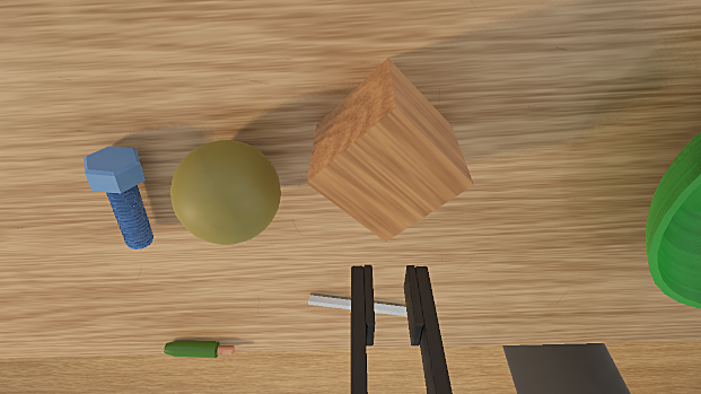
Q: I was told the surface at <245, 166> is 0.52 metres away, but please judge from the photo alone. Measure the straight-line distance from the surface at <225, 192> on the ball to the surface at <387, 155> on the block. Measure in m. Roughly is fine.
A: 0.06 metres
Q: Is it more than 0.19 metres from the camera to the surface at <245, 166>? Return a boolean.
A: false
